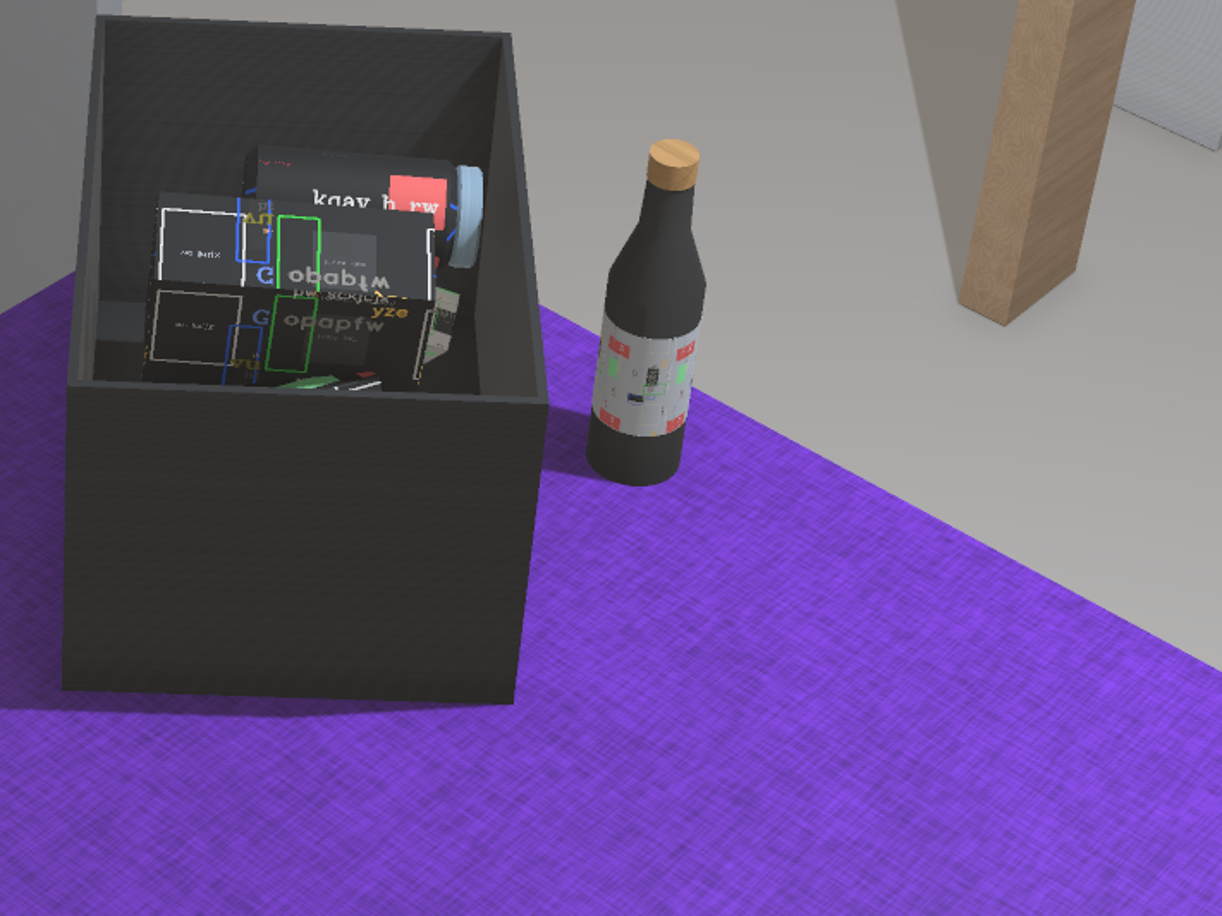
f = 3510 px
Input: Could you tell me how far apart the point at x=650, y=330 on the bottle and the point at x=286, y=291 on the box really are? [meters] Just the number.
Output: 0.26
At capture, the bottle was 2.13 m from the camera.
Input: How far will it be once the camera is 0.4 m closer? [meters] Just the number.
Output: 1.73
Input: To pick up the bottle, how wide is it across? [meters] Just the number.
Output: 0.06
